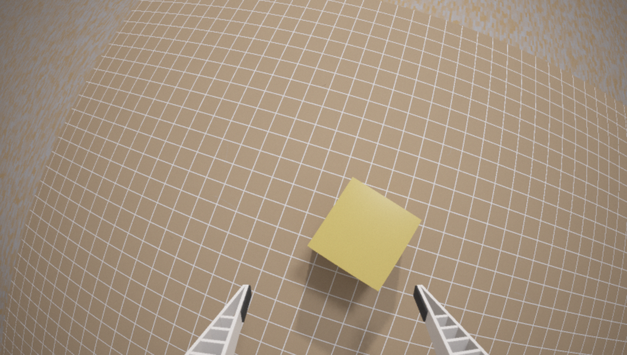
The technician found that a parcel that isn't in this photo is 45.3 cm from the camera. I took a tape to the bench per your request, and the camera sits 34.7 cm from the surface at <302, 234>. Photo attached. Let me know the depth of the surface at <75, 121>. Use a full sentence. The surface at <75, 121> has a depth from the camera of 40.9 cm.
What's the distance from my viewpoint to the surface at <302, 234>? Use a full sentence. The surface at <302, 234> has a depth from the camera of 34.7 cm.
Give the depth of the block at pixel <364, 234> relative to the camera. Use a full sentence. The distance from the camera to the block at pixel <364, 234> is 27.2 cm.
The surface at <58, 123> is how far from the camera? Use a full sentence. The camera depth at the surface at <58, 123> is 172.7 cm.
